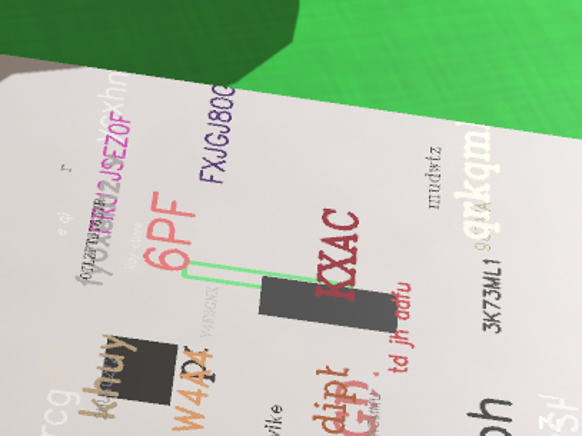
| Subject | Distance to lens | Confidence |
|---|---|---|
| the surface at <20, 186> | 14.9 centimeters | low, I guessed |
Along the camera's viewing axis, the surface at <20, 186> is 58.5 centimeters out.
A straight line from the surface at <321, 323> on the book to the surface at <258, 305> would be 1.7 centimeters long.
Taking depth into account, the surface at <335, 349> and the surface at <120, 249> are 6.2 centimeters apart.
